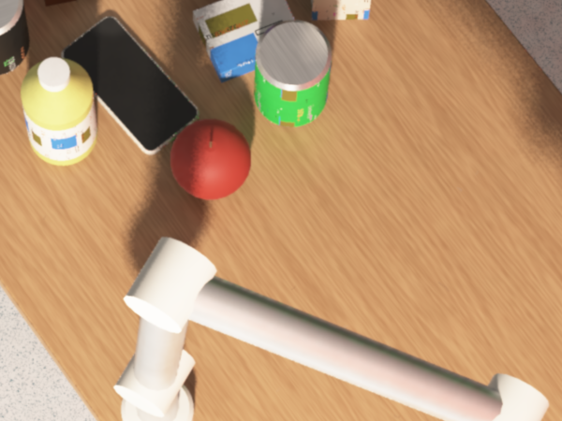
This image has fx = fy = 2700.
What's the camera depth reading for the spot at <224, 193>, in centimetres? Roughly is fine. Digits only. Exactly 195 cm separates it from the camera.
195
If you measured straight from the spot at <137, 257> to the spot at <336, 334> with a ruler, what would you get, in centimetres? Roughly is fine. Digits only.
37
